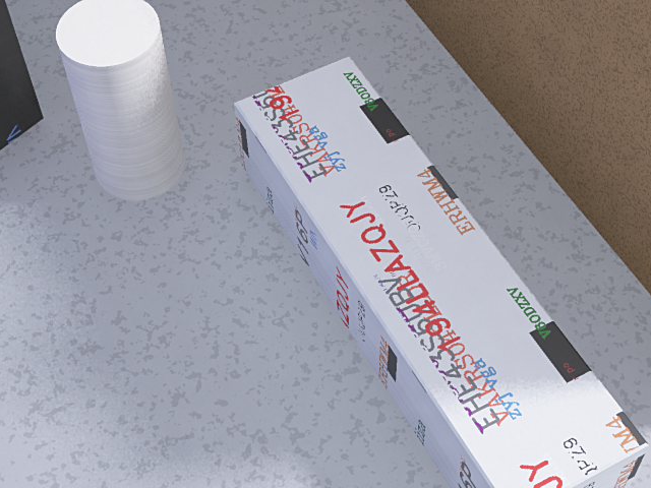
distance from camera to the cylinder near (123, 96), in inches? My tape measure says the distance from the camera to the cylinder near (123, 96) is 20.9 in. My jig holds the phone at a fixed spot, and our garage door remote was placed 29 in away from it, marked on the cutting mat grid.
20.9 in
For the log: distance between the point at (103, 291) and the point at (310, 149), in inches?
4.8 in
